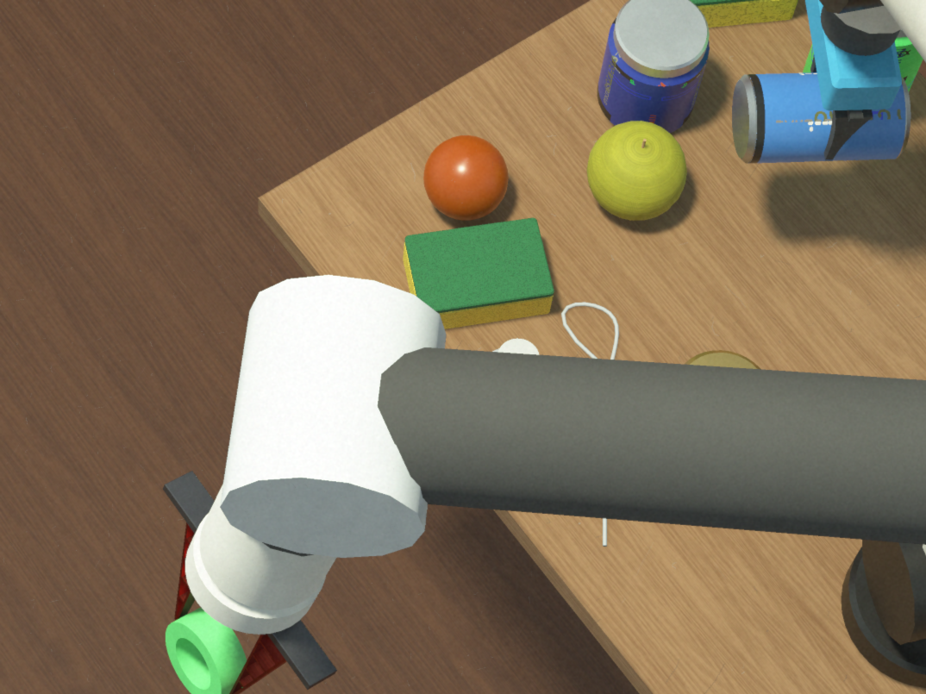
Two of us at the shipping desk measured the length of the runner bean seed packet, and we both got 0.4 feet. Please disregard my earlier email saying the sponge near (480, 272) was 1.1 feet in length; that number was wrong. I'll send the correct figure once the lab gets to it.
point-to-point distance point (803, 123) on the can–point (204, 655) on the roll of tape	2.2 feet.
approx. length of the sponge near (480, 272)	0.4 feet.
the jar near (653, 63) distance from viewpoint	6 feet.
